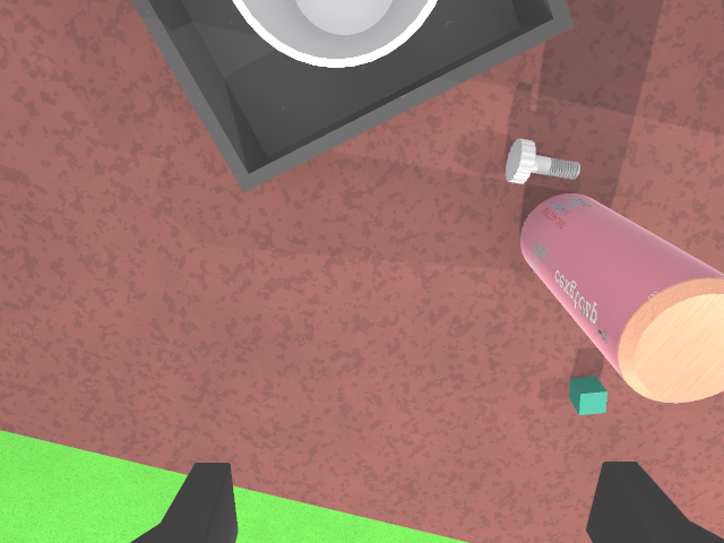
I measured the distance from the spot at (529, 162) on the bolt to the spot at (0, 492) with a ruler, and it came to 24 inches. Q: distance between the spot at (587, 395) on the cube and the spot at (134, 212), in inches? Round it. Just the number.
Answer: 11
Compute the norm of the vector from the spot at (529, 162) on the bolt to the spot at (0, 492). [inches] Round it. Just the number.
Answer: 24
